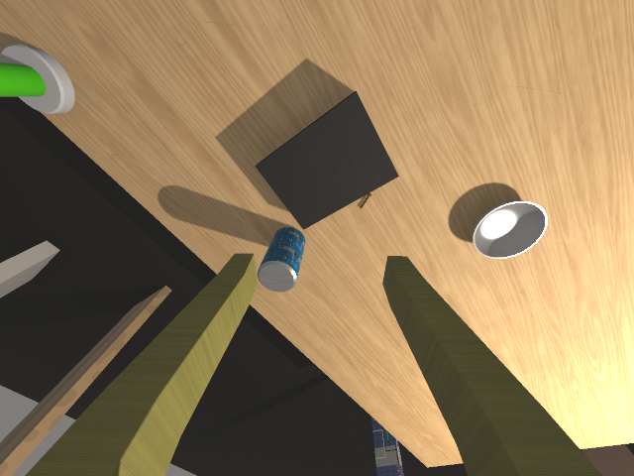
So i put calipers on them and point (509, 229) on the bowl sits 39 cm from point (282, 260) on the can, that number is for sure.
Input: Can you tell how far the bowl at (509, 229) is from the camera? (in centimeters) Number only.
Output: 40.9
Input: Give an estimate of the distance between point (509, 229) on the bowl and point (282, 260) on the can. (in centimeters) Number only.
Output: 39
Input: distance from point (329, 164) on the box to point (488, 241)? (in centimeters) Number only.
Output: 31.9
